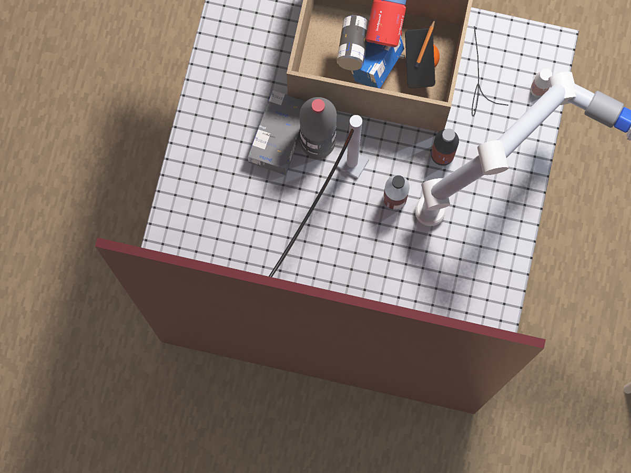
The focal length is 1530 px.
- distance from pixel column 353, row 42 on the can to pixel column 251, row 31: 0.34 meters
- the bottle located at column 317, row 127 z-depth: 3.59 meters
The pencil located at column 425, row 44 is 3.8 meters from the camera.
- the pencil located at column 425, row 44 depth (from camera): 3.8 meters
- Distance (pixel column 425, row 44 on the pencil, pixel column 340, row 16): 0.27 meters
